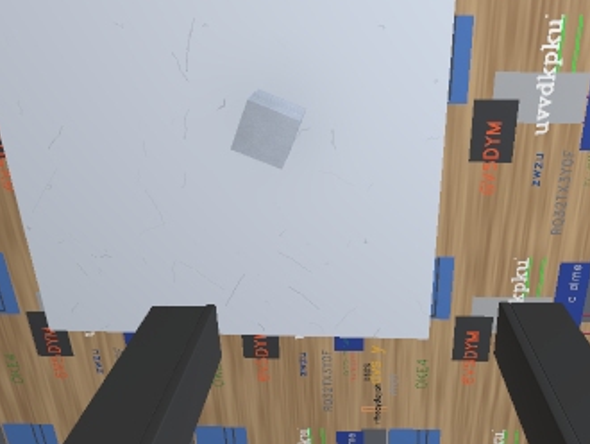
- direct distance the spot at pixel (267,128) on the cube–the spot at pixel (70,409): 29 cm
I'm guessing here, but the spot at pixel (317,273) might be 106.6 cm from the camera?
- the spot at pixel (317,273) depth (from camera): 35.8 cm
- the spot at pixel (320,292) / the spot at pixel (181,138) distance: 13.5 cm
